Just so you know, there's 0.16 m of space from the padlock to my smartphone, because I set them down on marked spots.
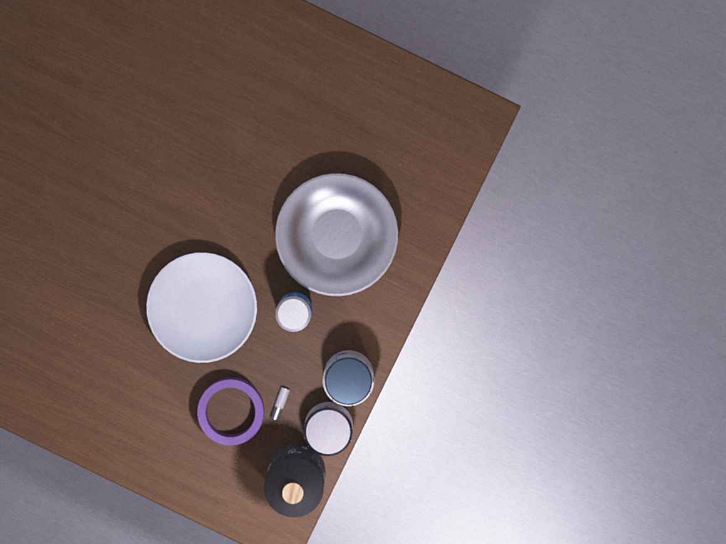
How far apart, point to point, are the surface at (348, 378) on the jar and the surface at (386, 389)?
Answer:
0.98 m
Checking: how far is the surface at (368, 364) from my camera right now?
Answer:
4.97 m
